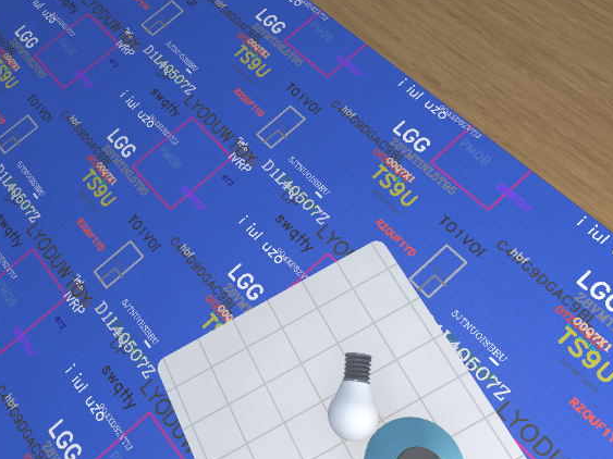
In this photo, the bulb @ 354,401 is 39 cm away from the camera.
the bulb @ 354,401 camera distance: 39 cm
